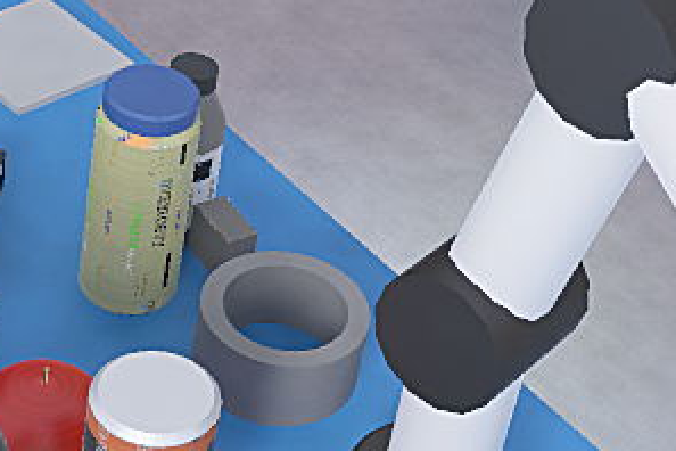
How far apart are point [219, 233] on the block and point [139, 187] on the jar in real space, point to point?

3.9in

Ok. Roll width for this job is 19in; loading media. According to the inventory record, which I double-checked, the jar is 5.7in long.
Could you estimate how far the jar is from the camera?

39in

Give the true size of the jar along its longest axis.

5.7in

